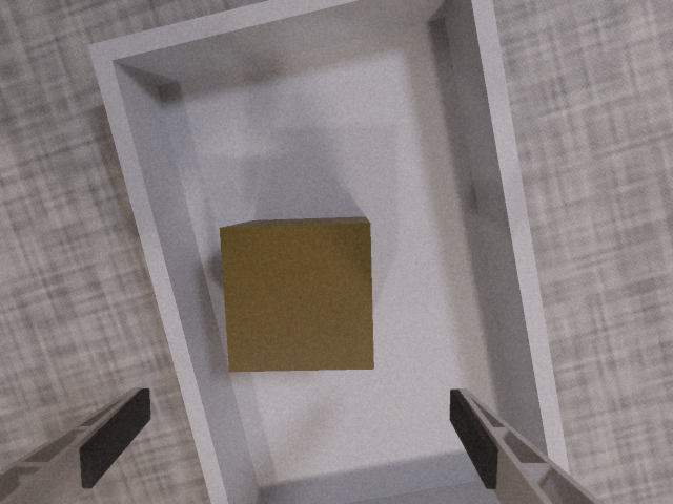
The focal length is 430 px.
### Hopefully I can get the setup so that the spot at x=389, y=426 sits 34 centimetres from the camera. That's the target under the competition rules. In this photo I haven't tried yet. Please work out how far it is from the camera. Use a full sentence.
The range from the camera to the spot at x=389, y=426 is 22 centimetres.

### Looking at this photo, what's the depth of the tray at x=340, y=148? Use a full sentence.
In camera coordinates, the tray at x=340, y=148 has a depth of 21 centimetres.

